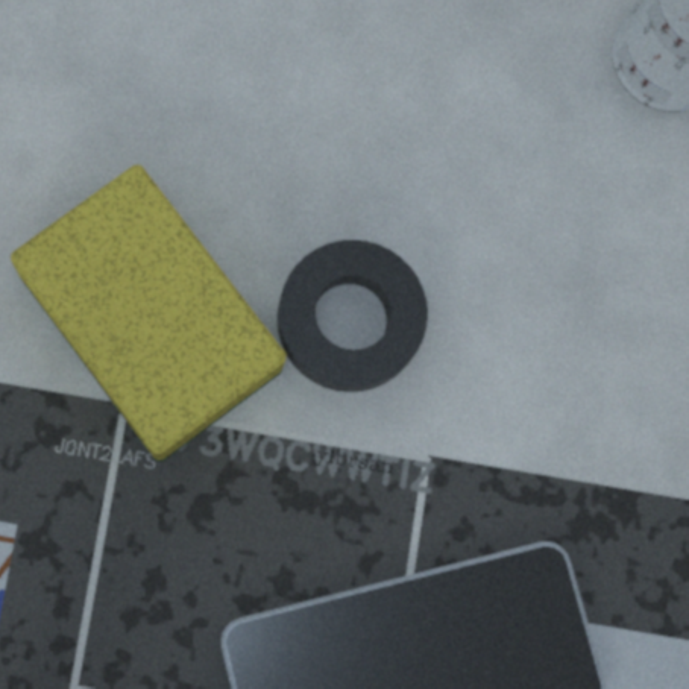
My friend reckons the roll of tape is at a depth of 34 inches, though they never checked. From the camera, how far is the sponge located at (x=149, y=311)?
~27.2 inches
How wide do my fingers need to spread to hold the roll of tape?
~2.6 inches
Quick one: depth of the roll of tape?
~28 inches
